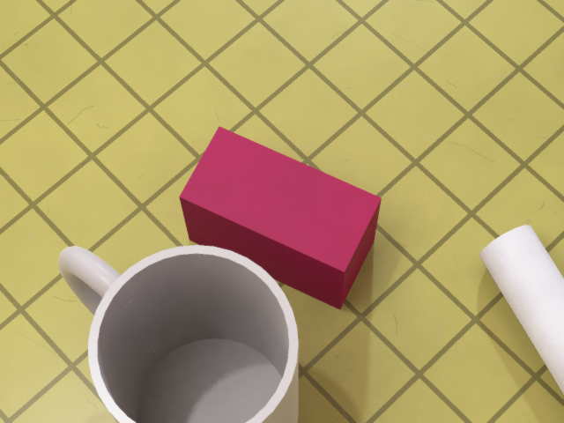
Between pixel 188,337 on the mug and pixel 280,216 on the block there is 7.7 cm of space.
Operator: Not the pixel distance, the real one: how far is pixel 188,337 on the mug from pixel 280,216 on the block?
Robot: 7.7 cm
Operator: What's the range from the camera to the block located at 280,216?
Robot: 55.4 cm
